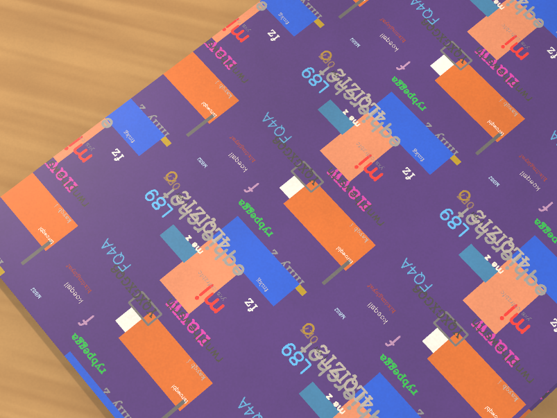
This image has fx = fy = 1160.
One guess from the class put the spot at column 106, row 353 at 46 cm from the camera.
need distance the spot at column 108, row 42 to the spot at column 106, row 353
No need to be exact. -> About 12 cm.
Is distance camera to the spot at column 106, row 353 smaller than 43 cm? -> Yes.
